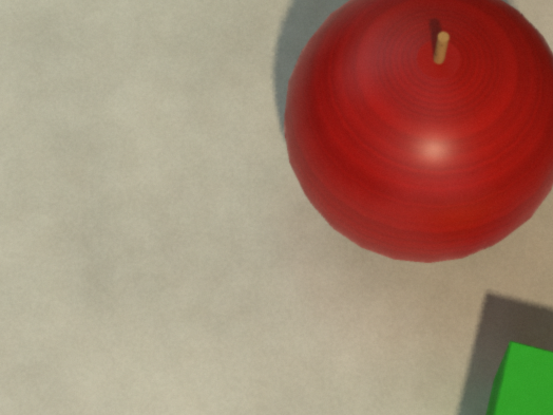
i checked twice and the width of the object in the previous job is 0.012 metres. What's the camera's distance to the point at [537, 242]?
0.449 metres

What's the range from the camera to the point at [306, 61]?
0.416 metres

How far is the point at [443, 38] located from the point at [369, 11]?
0.027 metres

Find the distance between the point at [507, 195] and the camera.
0.405 metres

